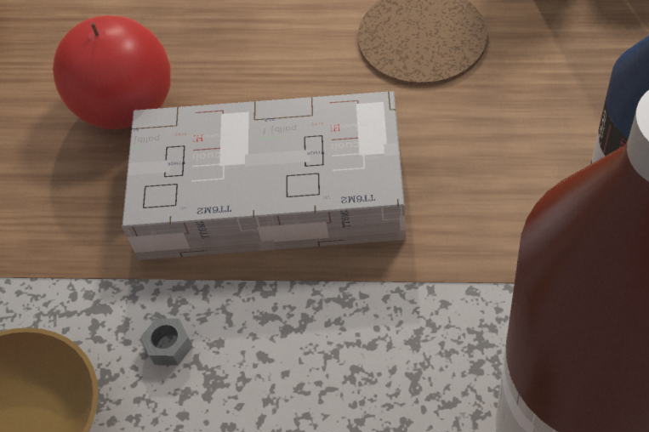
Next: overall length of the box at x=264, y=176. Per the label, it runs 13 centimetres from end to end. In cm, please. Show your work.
Real span ~ 13.0 cm (from the question)
So the length is 13.0 cm.
